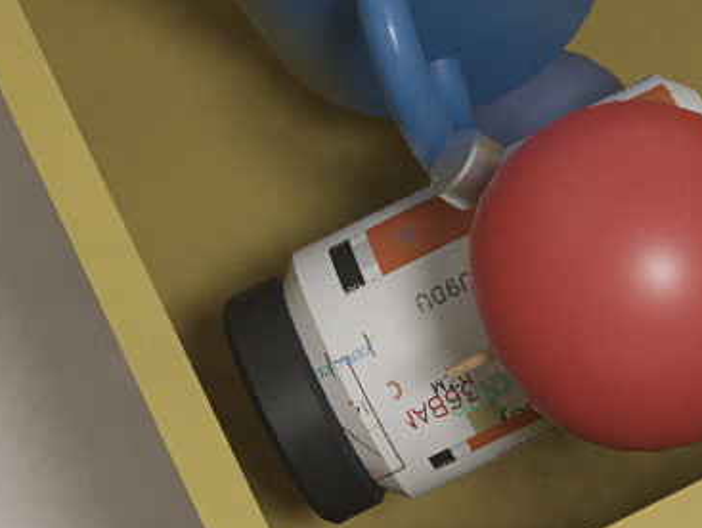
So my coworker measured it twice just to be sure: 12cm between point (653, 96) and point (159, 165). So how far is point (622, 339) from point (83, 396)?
16.4cm
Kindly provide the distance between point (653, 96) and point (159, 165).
12cm
